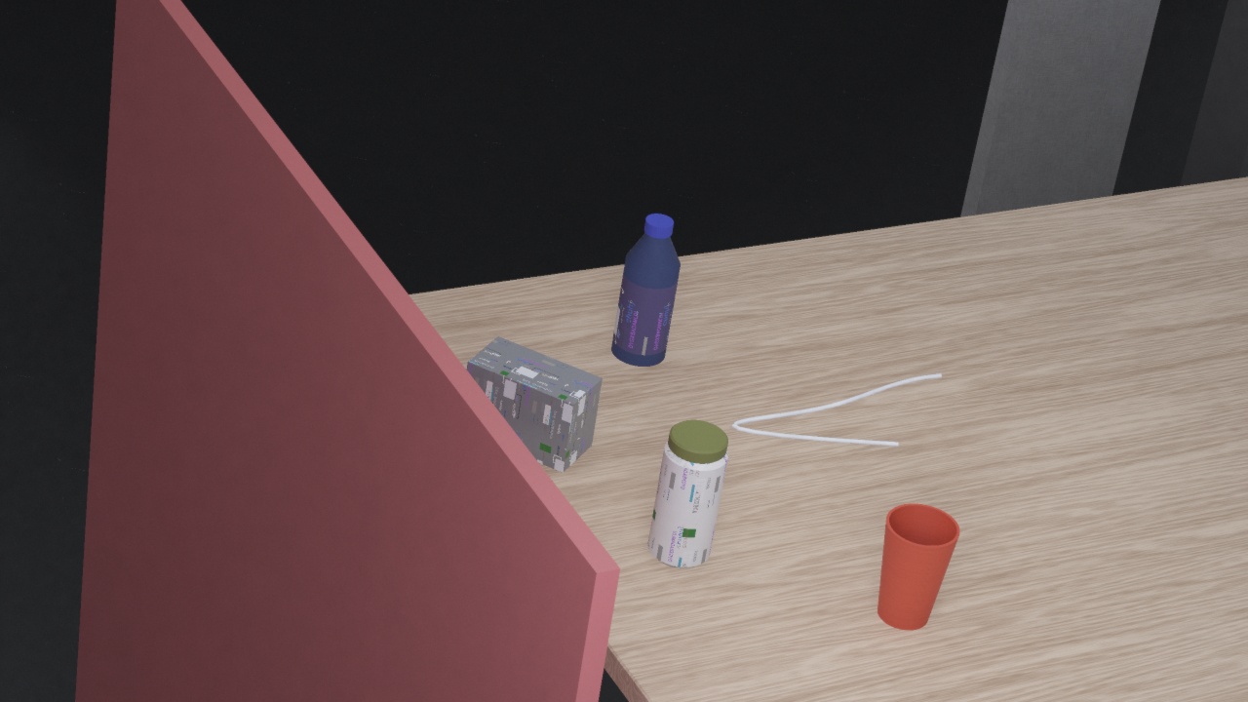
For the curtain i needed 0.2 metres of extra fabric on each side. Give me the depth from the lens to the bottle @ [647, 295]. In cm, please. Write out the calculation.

Physical span ≈ 17.4 cm
Edge pixels: (635, 366), (660, 215)
Apparent span = √((660 − 635)² + (366 − 215)²) = 153 px
Focal length ≈ 3220 px
Distance from the camera = focal length × physical span / apparent span = 3220 × 17.4 / 153 = 366.2 cm
